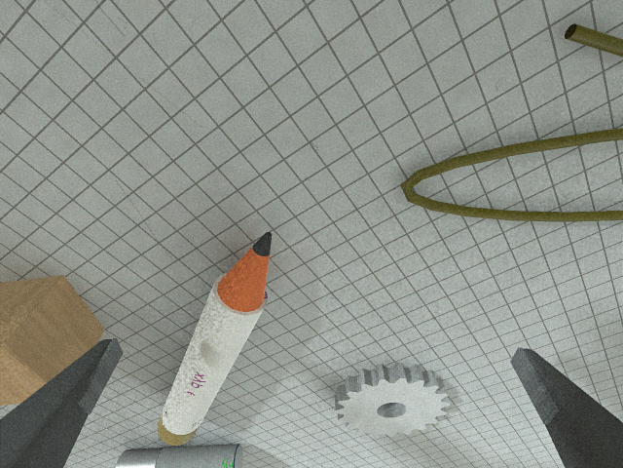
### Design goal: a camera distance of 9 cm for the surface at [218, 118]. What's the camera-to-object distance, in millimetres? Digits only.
89

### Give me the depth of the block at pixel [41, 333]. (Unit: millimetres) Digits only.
108

